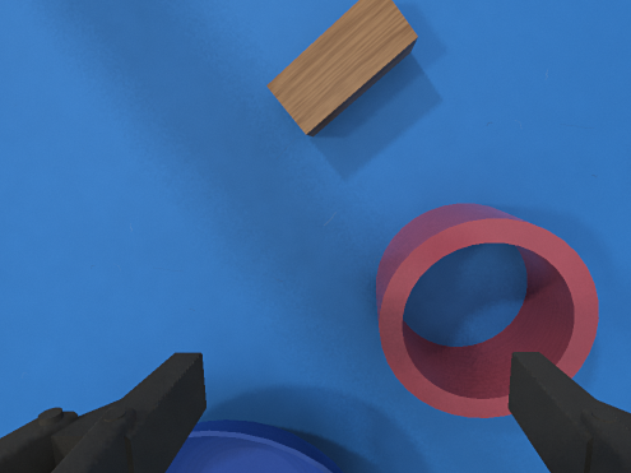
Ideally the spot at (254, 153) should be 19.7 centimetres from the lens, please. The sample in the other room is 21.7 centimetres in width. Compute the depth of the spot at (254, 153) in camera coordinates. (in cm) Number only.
20.3

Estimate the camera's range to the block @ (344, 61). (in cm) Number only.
16.3

